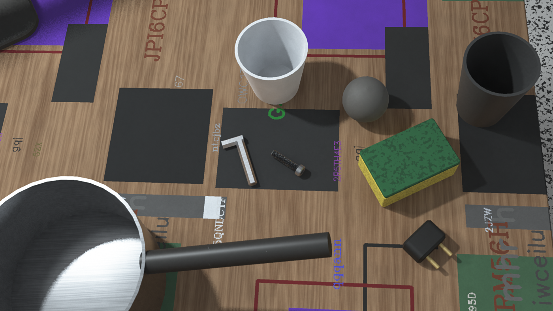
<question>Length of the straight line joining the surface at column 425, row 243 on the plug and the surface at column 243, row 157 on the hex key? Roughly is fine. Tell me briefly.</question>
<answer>That's roughly 21 cm.</answer>
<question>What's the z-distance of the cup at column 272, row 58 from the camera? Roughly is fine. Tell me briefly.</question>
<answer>Somewhere near 73 cm.</answer>
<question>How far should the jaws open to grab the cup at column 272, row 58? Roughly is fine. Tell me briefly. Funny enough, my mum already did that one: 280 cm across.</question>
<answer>Roughly 8 cm. The 280 cm figure must have the wrong number or unit.</answer>
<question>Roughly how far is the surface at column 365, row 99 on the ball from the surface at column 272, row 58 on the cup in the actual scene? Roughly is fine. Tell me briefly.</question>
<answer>They're about 13 cm apart.</answer>
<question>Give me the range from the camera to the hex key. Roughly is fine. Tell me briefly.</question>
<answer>About 69 cm.</answer>
